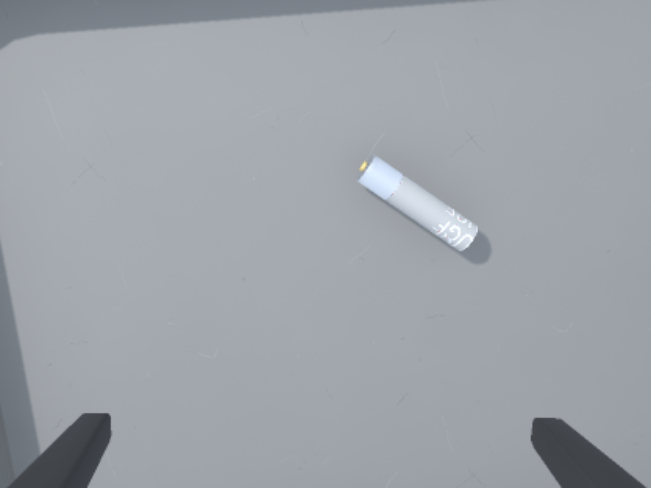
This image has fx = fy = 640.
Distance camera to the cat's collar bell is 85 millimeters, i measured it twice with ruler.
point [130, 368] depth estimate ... 234 millimeters
